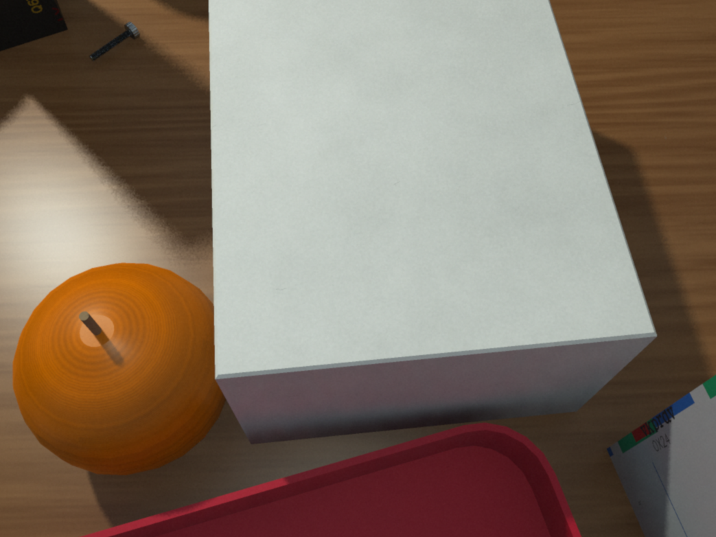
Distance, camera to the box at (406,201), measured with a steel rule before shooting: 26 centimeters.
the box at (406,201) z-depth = 26 centimeters
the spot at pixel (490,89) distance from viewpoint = 28 centimeters
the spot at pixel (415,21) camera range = 30 centimeters
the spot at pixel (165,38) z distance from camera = 42 centimeters
